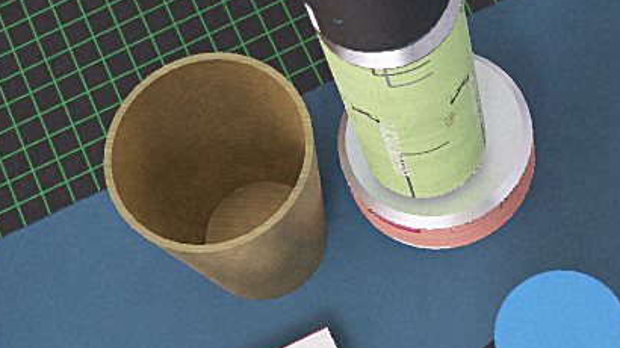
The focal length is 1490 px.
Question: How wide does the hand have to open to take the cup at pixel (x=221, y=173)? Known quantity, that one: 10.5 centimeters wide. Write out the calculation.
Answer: Physical size = 10.5 cm (given)
So the width is 10.5 cm.
